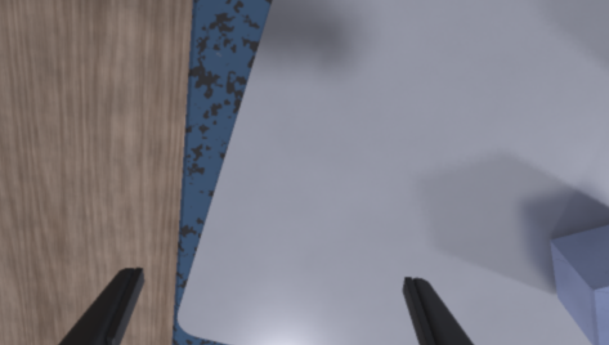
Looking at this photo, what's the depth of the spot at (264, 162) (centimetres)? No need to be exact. Approximately 23 cm.
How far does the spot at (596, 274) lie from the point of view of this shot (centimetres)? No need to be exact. Approximately 22 cm.
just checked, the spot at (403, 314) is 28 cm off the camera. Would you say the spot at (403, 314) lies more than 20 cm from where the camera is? Yes.
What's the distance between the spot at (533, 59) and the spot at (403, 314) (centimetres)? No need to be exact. Approximately 14 cm.
